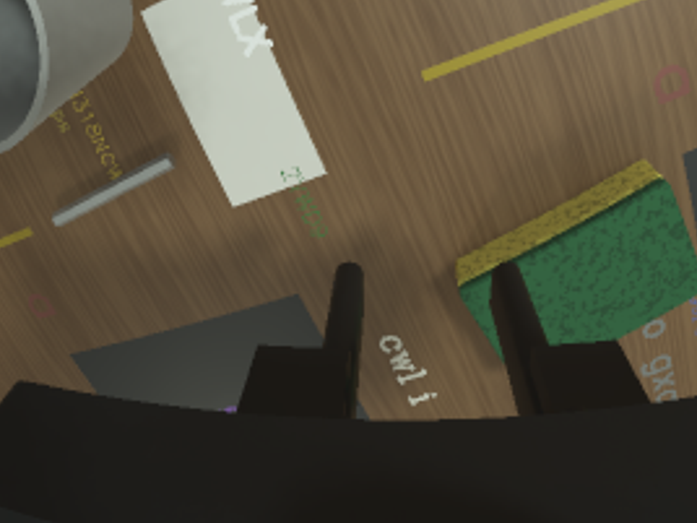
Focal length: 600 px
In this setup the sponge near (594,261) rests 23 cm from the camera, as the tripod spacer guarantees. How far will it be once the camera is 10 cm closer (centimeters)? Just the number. 13
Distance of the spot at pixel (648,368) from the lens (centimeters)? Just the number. 29.3
